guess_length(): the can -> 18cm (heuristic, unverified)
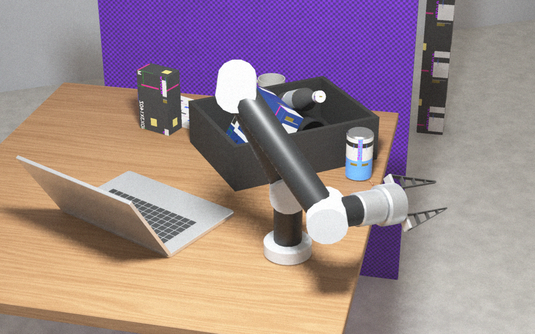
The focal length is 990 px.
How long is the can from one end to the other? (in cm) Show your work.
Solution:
Distance ~ 243.4 cm
Edges: (357, 180), (360, 127)
Span in pixels = sqrt((360 - 357)**2 + (180 - 127)**2) = 53 px
True span = distance * span in pixels / focal length = 243.4 * 53 / 990 = 13.0 cm
